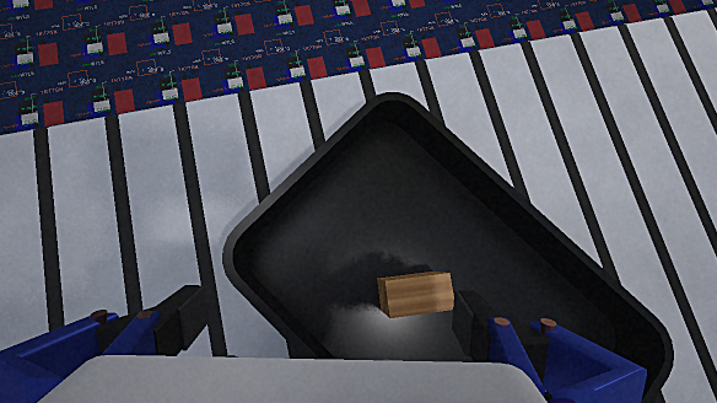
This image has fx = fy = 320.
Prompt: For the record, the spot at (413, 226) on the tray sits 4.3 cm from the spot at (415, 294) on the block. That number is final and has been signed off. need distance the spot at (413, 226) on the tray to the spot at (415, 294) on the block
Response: 4.3 cm

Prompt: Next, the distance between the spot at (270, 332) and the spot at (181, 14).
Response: ~86.6 cm

